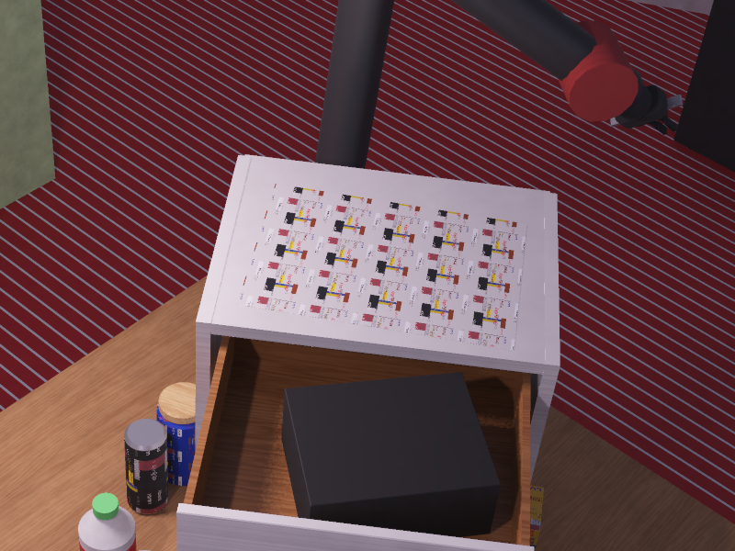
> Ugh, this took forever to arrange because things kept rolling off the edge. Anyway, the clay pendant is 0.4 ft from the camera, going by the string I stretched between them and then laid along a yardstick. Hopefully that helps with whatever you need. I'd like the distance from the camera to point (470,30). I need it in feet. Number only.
14.6
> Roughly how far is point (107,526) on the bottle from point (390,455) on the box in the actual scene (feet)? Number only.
1.4
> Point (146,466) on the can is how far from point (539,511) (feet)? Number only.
1.6
